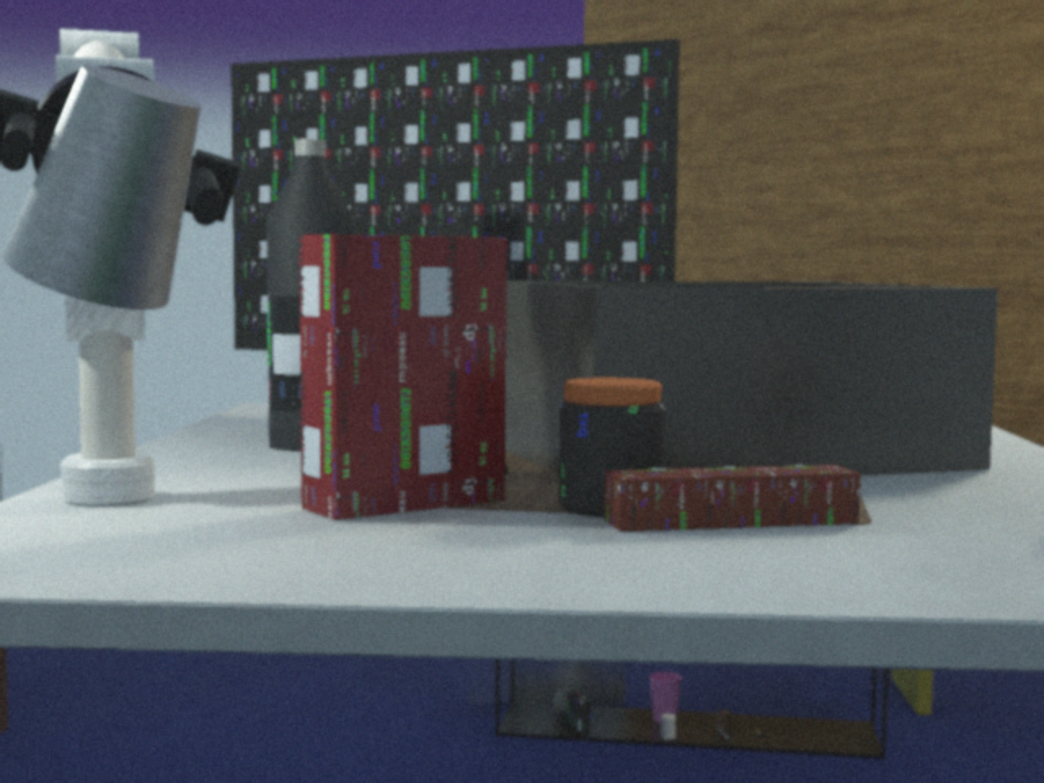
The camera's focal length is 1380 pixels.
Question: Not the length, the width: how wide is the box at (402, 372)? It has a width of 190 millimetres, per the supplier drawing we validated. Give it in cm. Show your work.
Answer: Real size = 19.0 cm (your figure)
There's nothing to calculate: the width is 19.0 cm.
